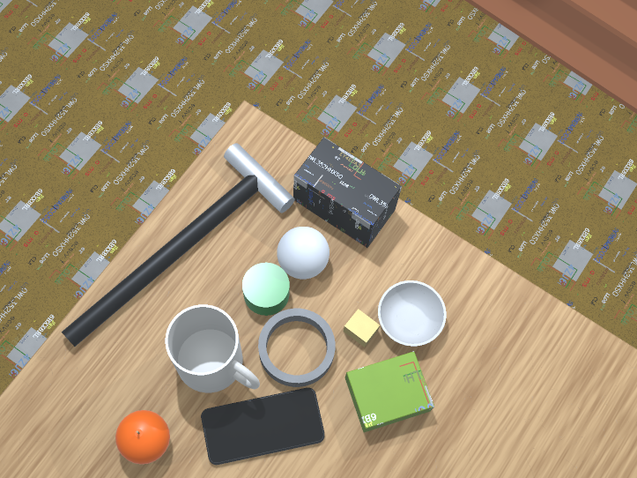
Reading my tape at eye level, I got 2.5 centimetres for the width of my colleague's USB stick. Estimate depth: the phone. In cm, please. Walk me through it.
True span ≈ 6.8 cm
Opposite edges: (256, 398), (268, 454)
Span in pixels = √((268 - 256)² + (454 - 398)²) = 57 px
Focal length ≈ 850 px
Depth = focal length × true span / span in pixels = 850 × 6.8 / 57 = 101.4 cm
